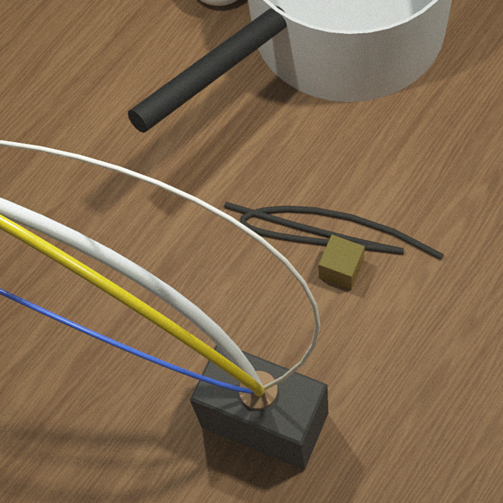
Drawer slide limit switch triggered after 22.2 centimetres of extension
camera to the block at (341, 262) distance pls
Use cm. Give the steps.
Real size ≈ 3.4 cm
Edges: (322, 255), (360, 269)
Apparent size = √((360 − 322)² + (269 − 255)²) = 40 px
Focal length ≈ 1070 px
Distance = focal length × real size ÷ apparent size = 1070 × 3.4 ÷ 40 = 91.0 cm
